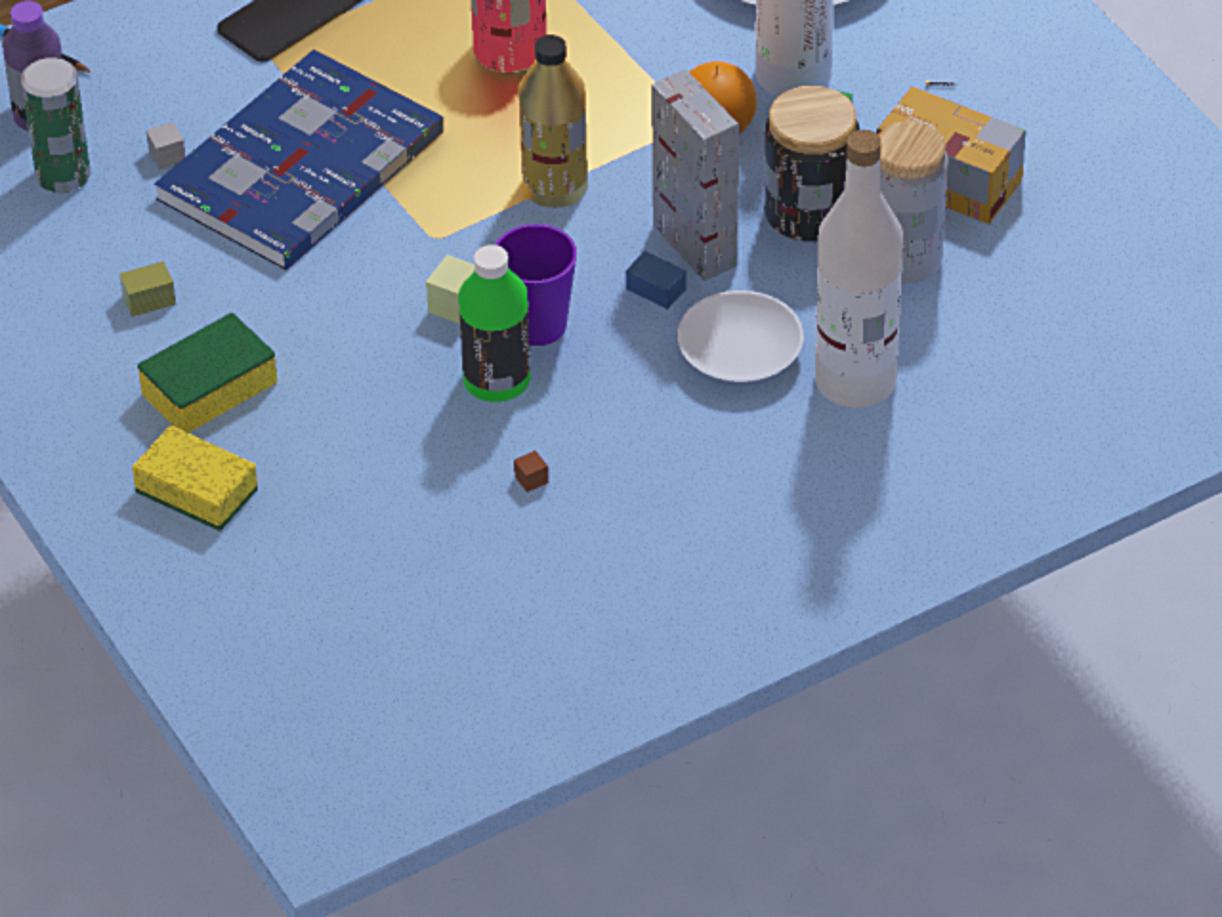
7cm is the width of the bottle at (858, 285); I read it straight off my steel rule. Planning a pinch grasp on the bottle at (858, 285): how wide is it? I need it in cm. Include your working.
True span ≈ 7.0 cm (your figure)
No estimate is needed, so the answer is 7.0 cm.
